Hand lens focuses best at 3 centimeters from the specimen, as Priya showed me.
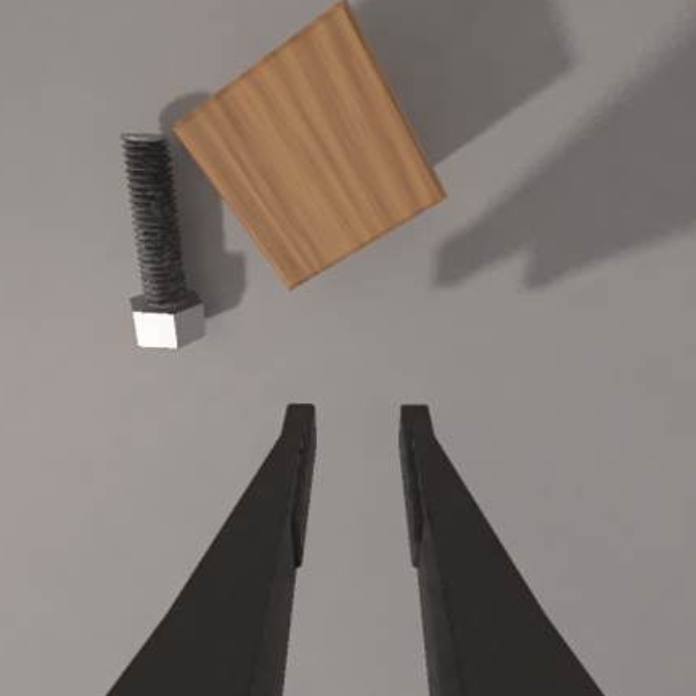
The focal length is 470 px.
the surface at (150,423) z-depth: 17.2 centimeters
